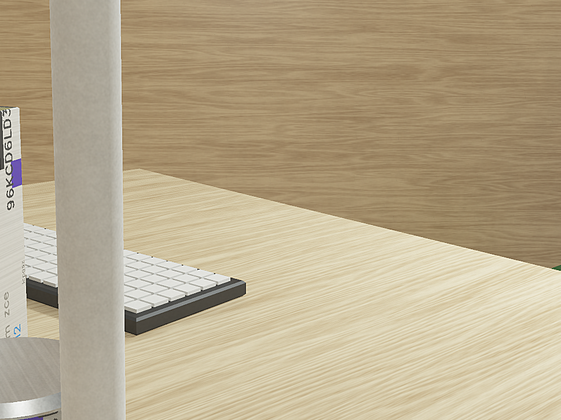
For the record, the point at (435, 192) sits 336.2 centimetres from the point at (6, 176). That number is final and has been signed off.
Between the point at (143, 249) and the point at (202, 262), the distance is 8.9 centimetres.
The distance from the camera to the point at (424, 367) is 75.5 centimetres.
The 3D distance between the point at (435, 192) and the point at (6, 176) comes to 336.2 centimetres.
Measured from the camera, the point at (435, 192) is 391.6 centimetres away.
